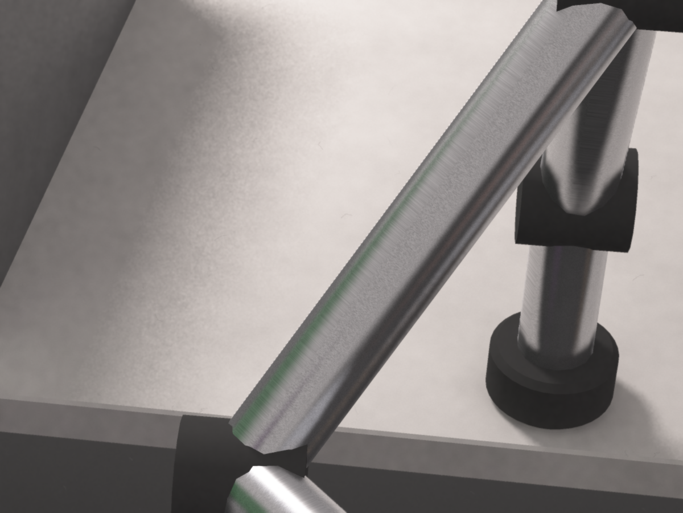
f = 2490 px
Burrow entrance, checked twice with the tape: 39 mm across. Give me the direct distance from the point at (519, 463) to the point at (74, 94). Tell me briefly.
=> Looks like 396 mm.
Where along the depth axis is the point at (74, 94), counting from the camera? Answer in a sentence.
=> That's 1601 mm.
